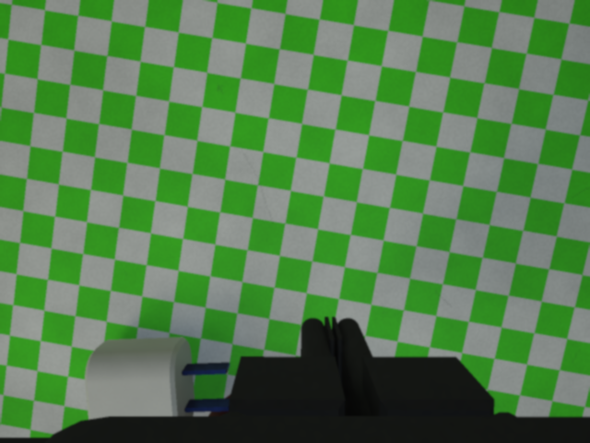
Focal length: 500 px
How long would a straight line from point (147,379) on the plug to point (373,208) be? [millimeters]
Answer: 92
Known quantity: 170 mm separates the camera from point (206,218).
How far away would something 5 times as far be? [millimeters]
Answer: 850
